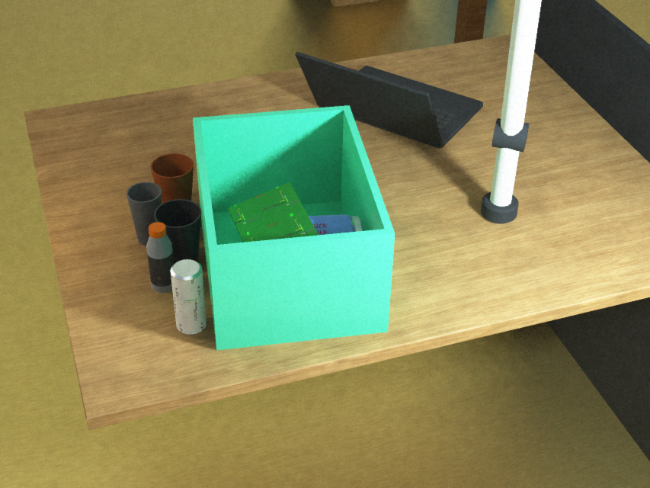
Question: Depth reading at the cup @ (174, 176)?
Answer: That's 2.03 meters.

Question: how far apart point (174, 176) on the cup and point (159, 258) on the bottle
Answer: approx 0.29 meters

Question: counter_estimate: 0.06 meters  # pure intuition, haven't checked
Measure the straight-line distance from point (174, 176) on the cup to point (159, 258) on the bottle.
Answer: Roughly 0.29 meters in a straight line.

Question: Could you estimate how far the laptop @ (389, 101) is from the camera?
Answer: Estimated at 2.14 meters.

